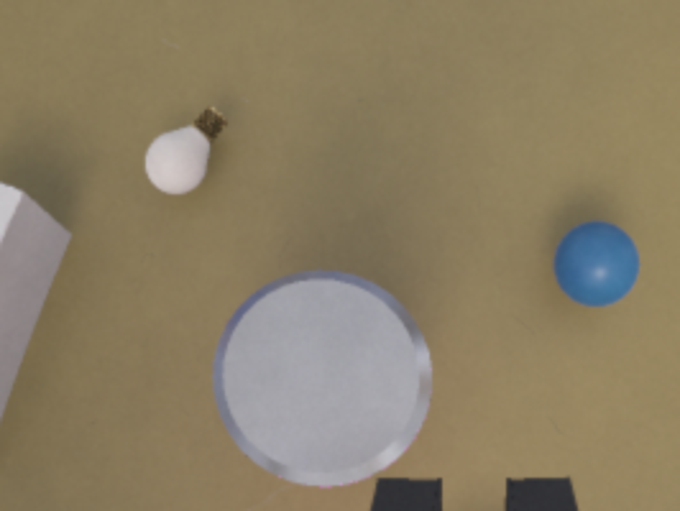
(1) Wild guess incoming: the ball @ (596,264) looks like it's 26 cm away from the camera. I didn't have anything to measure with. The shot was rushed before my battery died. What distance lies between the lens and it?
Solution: Approximately 31.1 cm.
